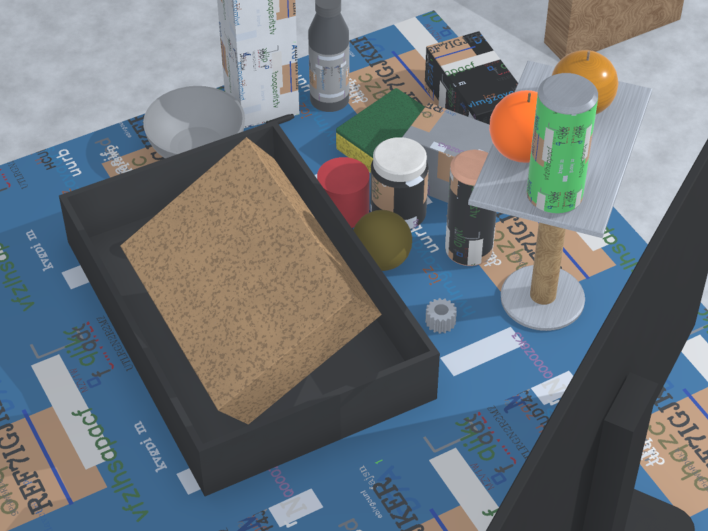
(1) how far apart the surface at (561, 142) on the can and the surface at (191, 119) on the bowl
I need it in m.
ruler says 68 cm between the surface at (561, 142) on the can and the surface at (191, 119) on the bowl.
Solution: 0.68
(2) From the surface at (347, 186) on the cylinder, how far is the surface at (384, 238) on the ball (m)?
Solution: 0.1
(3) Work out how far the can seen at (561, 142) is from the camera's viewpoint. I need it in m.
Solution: 1.55
